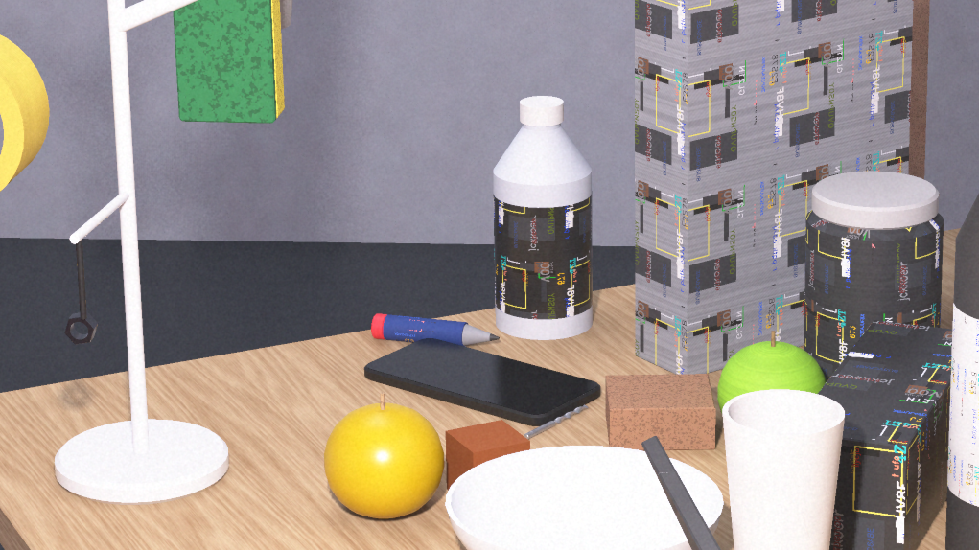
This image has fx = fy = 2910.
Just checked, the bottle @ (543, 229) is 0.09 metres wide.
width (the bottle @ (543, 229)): 0.09 metres
